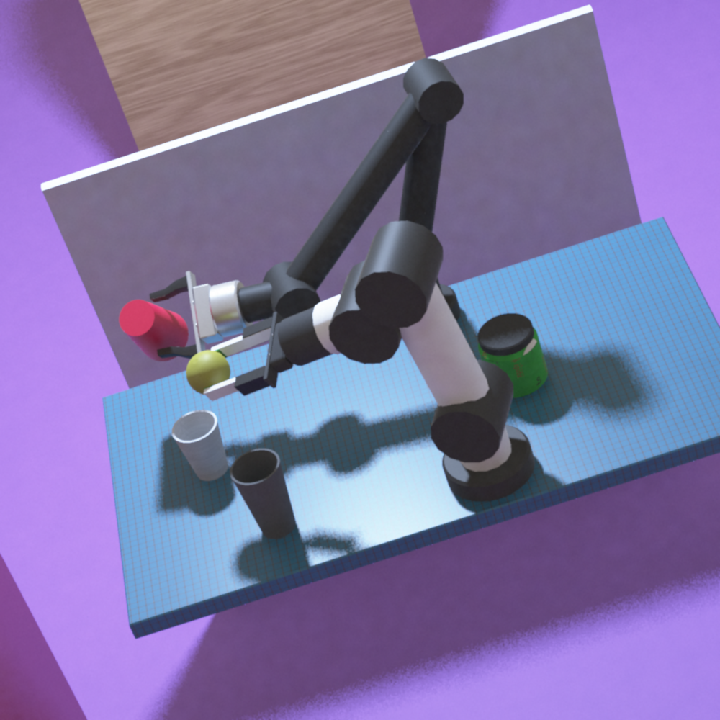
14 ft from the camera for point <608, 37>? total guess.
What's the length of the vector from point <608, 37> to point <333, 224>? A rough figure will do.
8 ft
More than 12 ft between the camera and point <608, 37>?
yes
